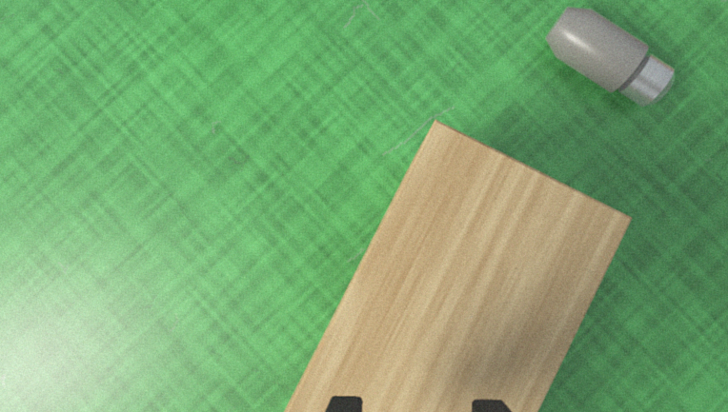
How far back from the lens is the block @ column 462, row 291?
128 millimeters
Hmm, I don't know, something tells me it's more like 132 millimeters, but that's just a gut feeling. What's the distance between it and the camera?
128 millimeters
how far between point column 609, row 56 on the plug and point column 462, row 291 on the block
107 millimeters
